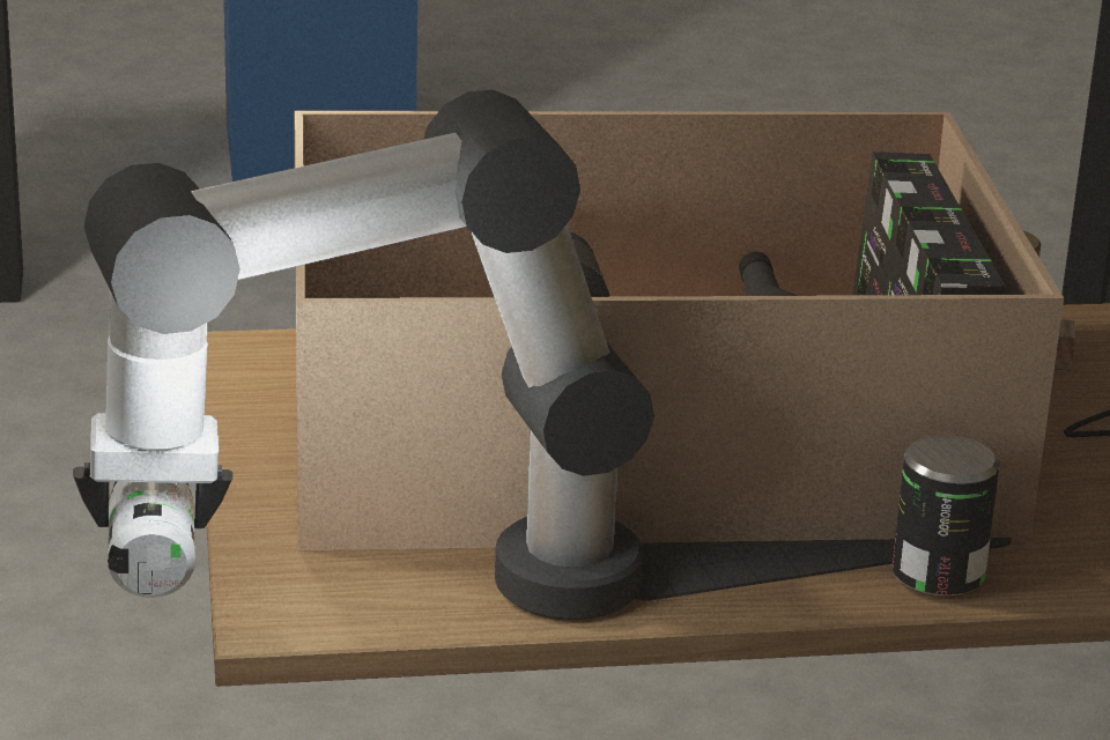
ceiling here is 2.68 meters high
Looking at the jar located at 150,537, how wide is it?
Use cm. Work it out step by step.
Distance from the camera ≈ 185.3 cm
Edges: (108, 539), (193, 539)
Size in the image = 193 - 108 = 85 px
Focal length ≈ 2610 px
Real size = distance from the camera · size in the image / focal length = 185.3 · 85 / 2610 = 6.0 cm
